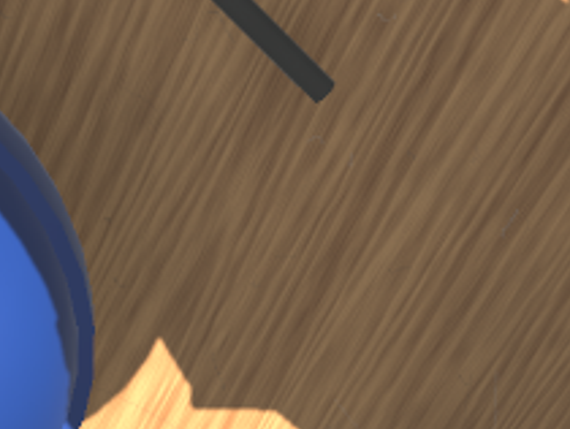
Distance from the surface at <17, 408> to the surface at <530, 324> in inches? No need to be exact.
5in

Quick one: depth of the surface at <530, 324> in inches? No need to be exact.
9in

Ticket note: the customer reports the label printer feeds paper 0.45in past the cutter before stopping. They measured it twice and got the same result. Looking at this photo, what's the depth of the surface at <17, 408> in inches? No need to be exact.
8in

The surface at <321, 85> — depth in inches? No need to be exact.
8in

